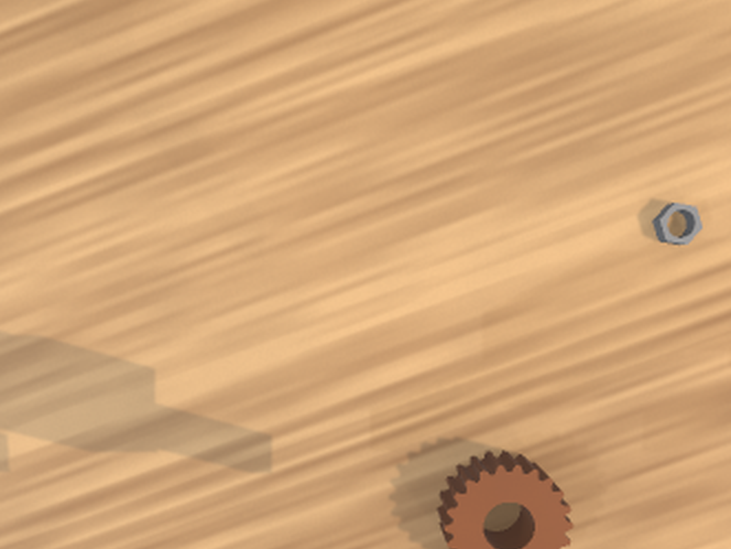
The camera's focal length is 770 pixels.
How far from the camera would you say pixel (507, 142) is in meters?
0.204 metres
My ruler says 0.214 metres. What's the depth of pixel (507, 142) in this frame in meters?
0.214 metres
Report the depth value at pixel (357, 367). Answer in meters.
0.213 metres
